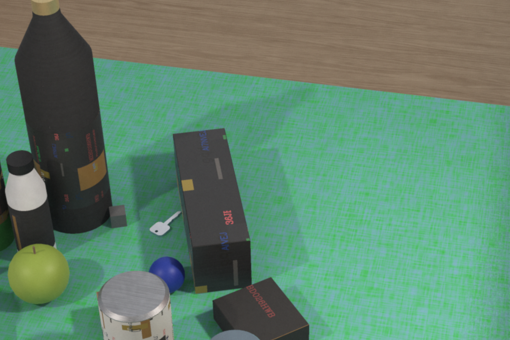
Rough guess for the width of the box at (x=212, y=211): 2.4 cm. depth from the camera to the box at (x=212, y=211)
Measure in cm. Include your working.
Real span ~ 7.1 cm
Opposite edges: (182, 215), (242, 205)
Apparent span = sqrt((242 - 182)**2 + (215 - 205)**2) = 61 px
Focal length ~ 1160 px
Distance from the camera = focal length * real span / apparent span = 1160 * 7.1 / 61 = 135.0 cm
